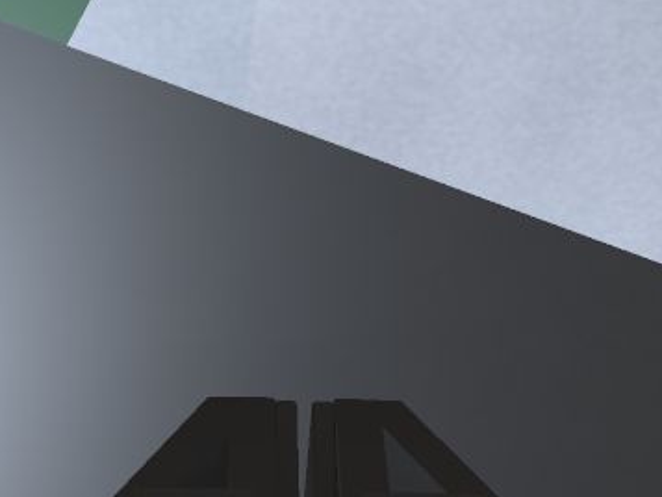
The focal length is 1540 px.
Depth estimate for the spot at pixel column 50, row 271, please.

about 13.5 cm

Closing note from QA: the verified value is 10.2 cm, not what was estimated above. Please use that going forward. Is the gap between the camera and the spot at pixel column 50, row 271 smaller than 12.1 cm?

yep

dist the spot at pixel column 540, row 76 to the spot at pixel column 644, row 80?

about 0.6 cm

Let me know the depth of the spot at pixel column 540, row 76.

about 9.2 cm

